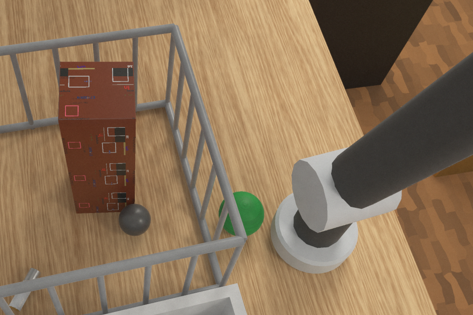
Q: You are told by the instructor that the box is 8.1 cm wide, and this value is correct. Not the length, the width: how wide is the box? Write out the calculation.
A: True size = 8.1 cm, as given
No estimate is needed, so the answer is 8.1 cm.
